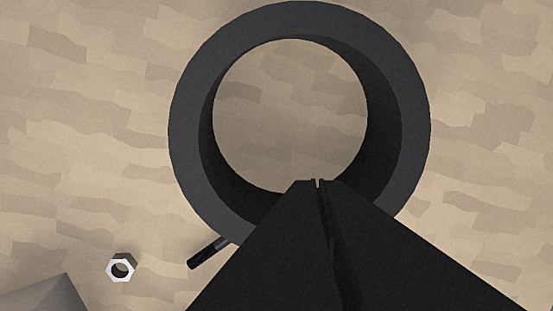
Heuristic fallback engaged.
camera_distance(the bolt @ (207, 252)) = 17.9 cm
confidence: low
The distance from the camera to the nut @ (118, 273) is 20.6 cm.
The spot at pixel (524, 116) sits 19.9 cm from the camera.
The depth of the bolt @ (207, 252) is 20.1 cm.
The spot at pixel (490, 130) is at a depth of 20 cm.
